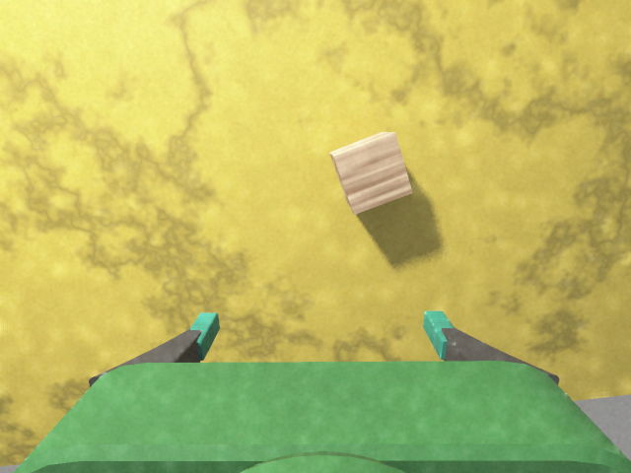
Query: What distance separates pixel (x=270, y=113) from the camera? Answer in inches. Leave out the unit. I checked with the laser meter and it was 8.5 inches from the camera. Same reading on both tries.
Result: 8.5
